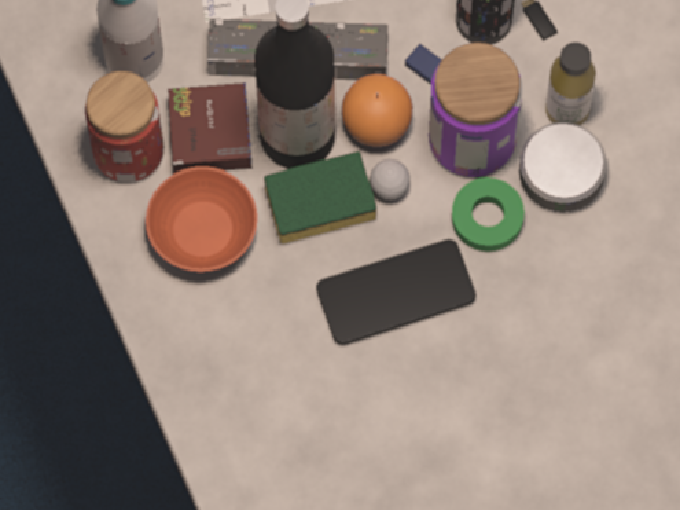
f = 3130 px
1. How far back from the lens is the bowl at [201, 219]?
3.08 m.
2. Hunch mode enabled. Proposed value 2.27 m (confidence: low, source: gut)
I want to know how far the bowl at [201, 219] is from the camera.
3.08 m.
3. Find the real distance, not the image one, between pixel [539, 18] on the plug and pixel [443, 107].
0.22 m.
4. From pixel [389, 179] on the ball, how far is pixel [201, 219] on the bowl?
0.19 m.
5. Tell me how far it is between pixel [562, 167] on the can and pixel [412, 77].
0.19 m.
